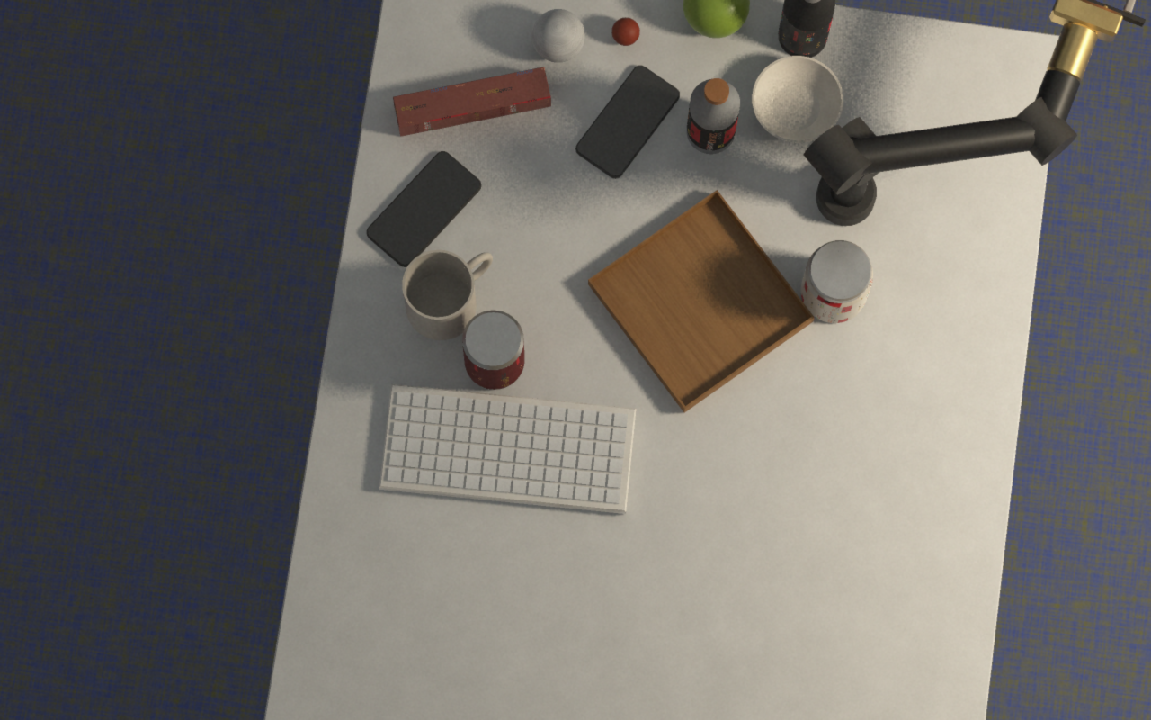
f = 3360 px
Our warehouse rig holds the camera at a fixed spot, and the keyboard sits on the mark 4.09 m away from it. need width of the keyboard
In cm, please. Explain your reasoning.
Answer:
Distance from the camera = 409.0 cm (your figure)
Endpoints: (502, 500), (512, 396)
Span in the image = sqrt((512 - 502)^2 + (500 - 396)^2) = 104 px
Physical span = distance from the camera * span in the image / focal length = 409.0 * 104 / 3360 = 12.7 cm
